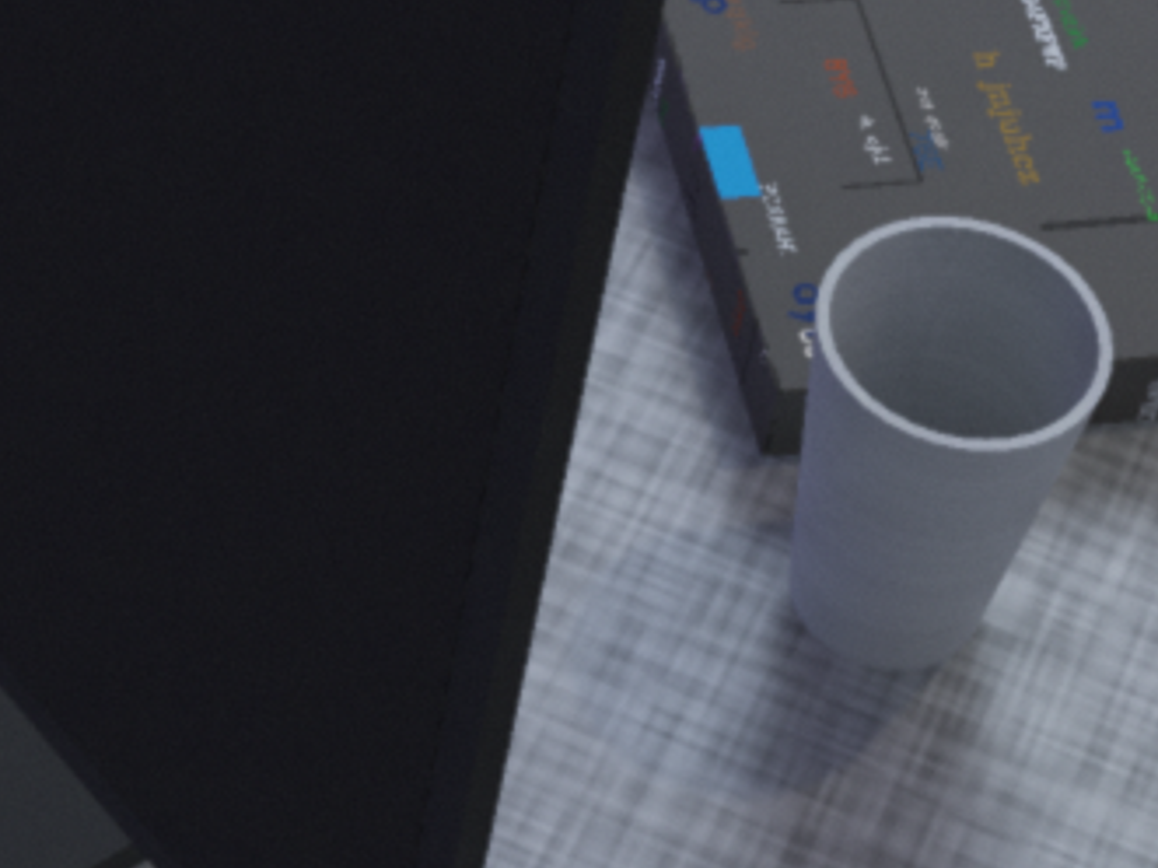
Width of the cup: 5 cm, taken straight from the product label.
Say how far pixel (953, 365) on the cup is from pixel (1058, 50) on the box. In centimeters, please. It comes to 12.1 centimeters.
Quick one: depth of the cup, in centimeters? The camera is 83.1 centimeters from the cup.
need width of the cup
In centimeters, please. 5 centimeters wide.
